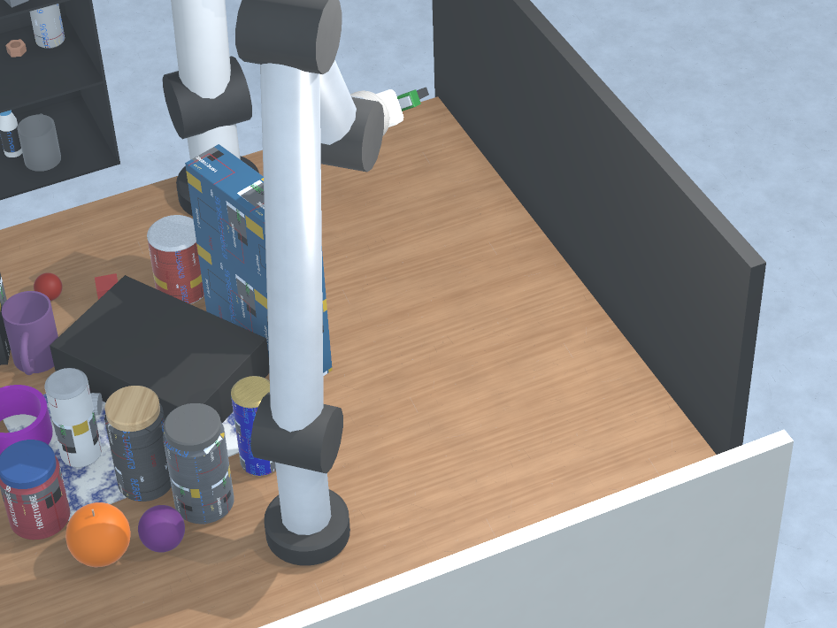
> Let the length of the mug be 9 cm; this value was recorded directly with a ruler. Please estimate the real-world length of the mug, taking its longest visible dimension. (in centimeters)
9 cm
